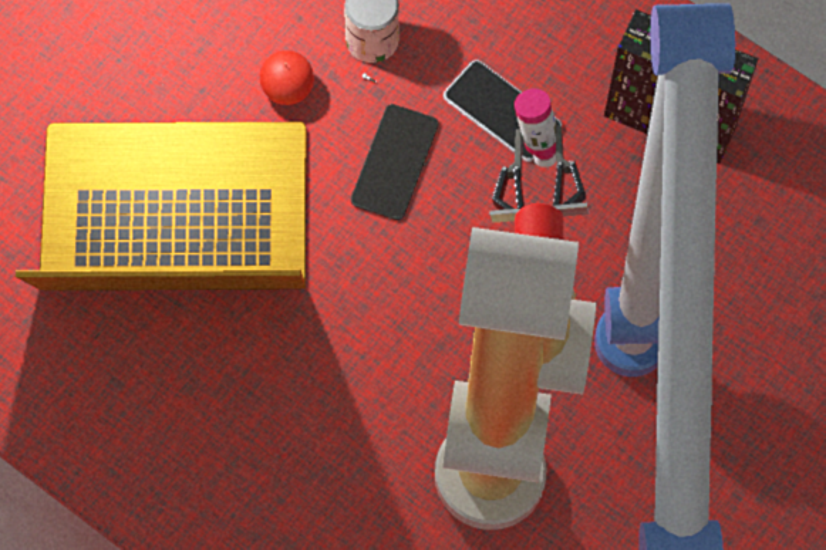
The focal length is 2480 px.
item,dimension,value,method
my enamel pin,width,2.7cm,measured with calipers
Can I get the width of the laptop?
35cm
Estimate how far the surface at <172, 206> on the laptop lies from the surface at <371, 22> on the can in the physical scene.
37cm
